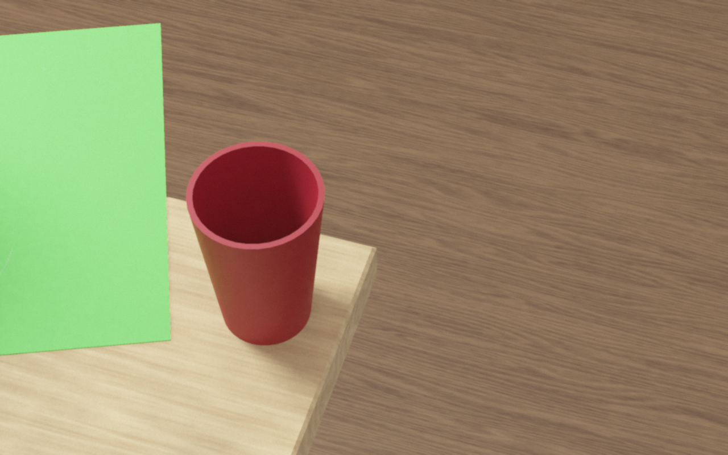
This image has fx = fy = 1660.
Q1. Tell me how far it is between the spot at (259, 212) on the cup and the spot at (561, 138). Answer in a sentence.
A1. A straight line from the spot at (259, 212) on the cup to the spot at (561, 138) would be 97.6 centimeters long.

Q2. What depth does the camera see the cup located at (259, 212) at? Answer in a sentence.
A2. The z-distance from the camera to the cup located at (259, 212) is 85 centimeters.

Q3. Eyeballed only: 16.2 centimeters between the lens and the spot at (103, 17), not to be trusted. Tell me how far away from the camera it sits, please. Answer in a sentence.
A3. The spot at (103, 17) has a depth from the camera of 190.5 centimeters.

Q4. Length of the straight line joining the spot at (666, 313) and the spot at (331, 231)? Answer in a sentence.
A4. The distance from the spot at (666, 313) to the spot at (331, 231) is 34.9 centimeters.

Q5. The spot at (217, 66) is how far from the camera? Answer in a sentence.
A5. The distance between the lens and the spot at (217, 66) is 185.5 centimeters.

